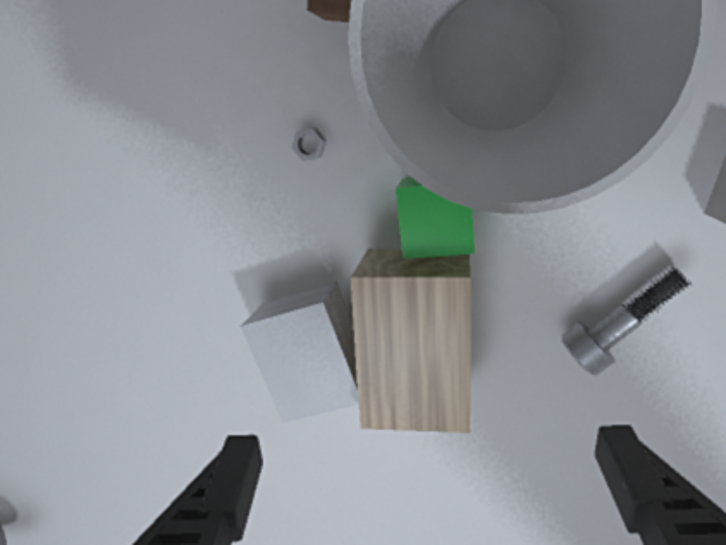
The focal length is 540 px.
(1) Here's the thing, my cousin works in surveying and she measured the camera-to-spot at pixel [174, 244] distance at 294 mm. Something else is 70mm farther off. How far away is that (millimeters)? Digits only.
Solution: 364
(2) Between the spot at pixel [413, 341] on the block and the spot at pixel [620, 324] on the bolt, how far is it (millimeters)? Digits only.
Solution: 98
